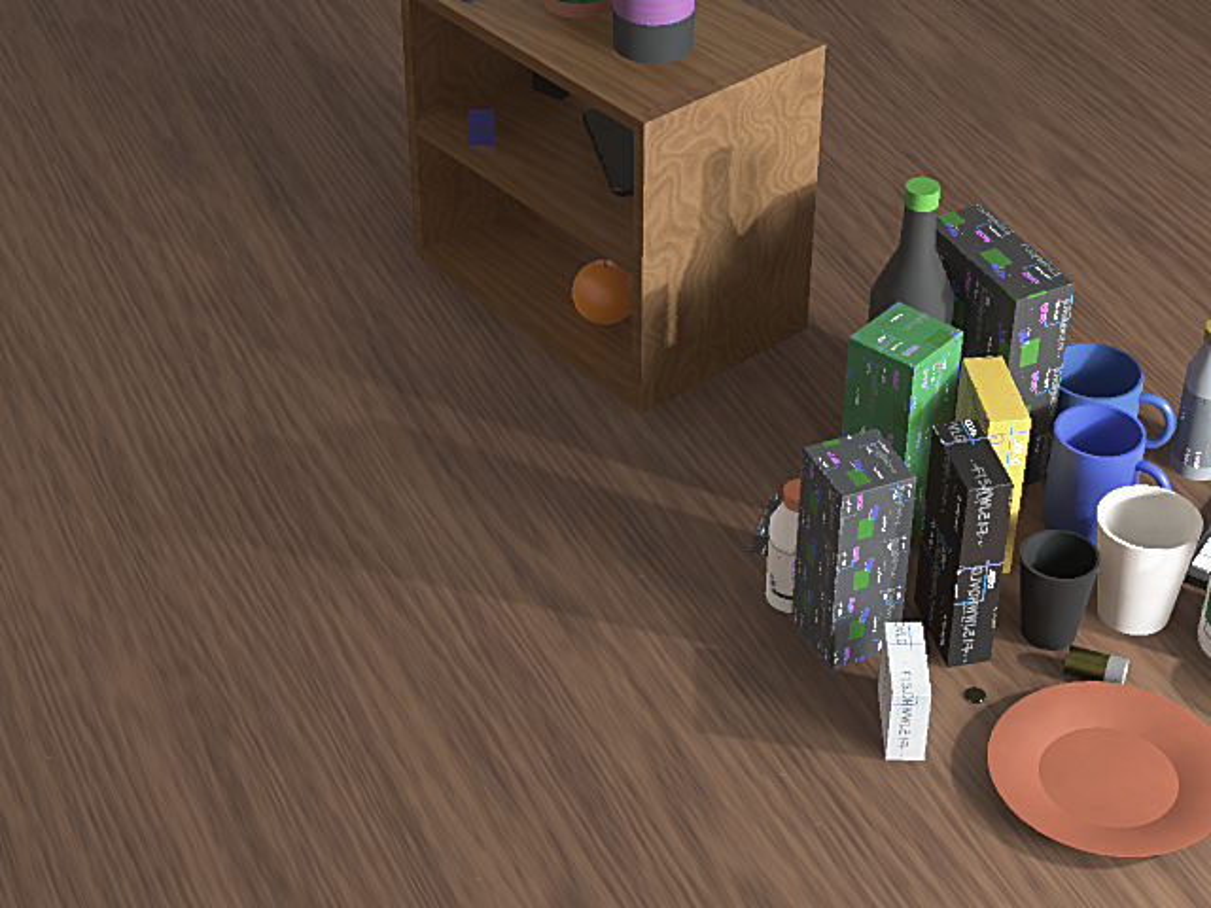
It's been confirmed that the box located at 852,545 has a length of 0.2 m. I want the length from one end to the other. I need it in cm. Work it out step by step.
Actual size ≈ 20.0 cm (your figure)
So the length is 20.0 cm.
